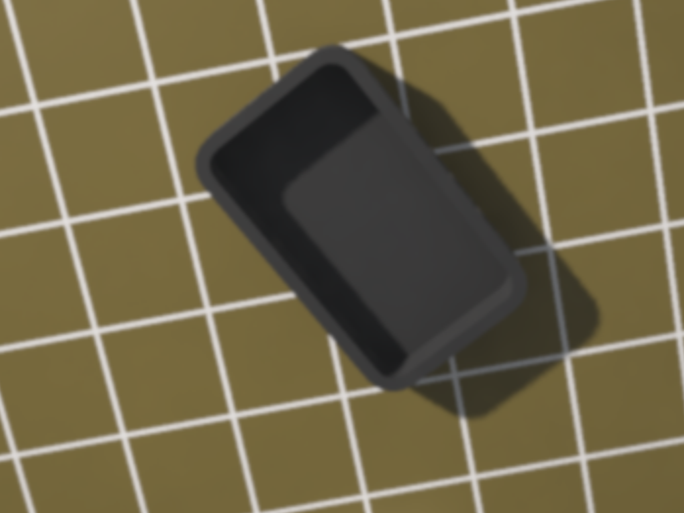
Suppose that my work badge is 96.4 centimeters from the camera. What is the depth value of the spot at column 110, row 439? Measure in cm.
38.7 cm
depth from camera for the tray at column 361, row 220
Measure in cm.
36.1 cm
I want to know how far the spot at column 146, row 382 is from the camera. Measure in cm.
38.1 cm
